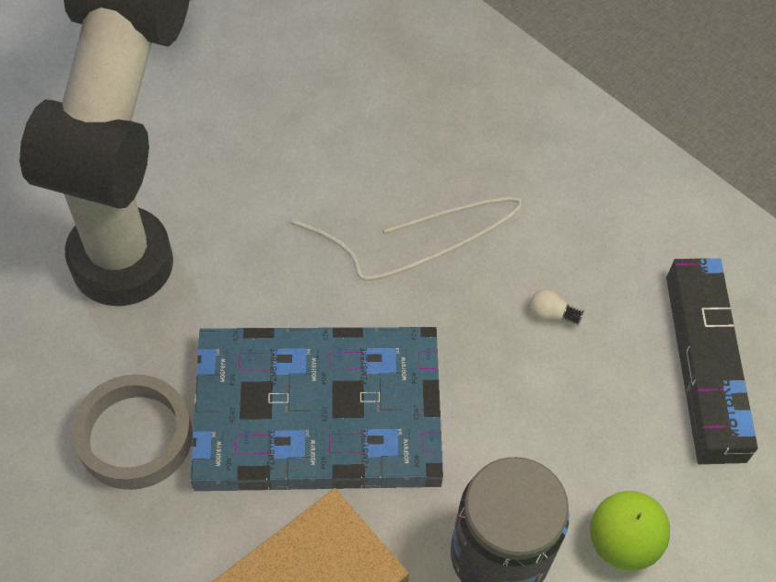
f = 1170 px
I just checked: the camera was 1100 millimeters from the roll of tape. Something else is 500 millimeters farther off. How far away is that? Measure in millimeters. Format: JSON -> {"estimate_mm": 1600}
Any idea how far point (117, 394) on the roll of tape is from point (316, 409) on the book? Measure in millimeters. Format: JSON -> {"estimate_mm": 188}
